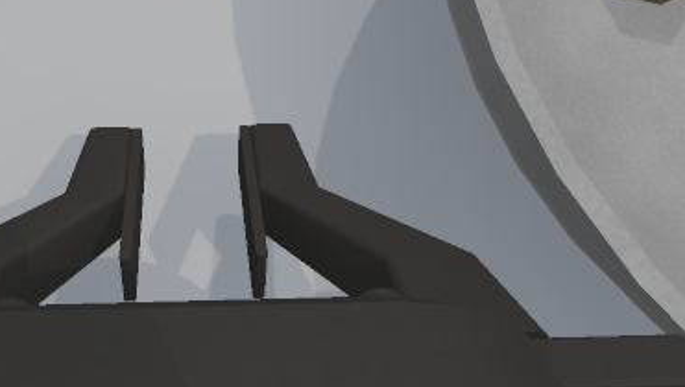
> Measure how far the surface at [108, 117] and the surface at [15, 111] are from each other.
approx. 1.7 centimeters
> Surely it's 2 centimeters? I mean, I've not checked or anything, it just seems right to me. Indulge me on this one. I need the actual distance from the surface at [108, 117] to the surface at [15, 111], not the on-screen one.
approx. 1.7 centimeters
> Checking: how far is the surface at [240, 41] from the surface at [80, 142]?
approx. 3.7 centimeters
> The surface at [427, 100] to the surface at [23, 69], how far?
approx. 7.9 centimeters
